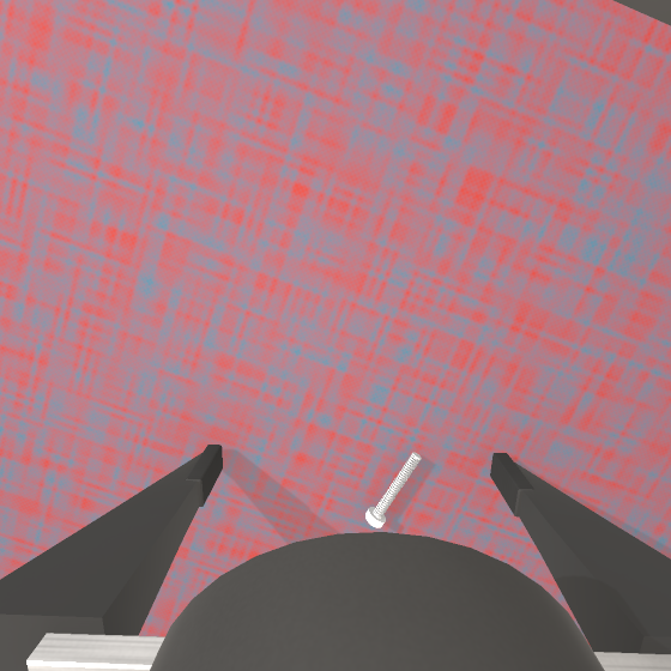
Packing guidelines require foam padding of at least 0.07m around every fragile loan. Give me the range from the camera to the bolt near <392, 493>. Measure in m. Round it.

0.15m

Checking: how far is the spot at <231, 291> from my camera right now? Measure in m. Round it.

0.14m

